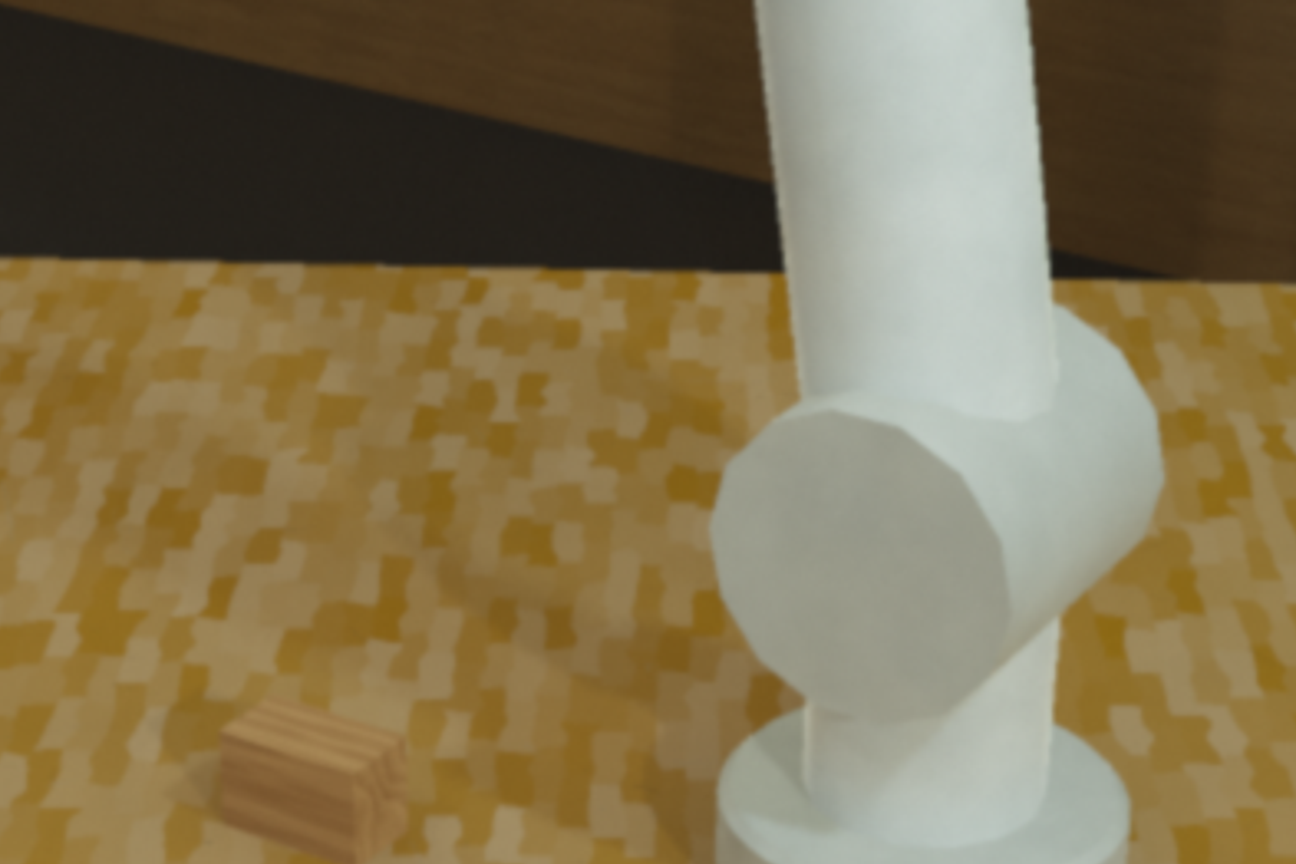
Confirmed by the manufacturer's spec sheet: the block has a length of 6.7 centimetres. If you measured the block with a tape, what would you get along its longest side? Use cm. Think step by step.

True span ≈ 6.7 cm (your figure)
There's nothing to calculate: the length is 6.7 cm.
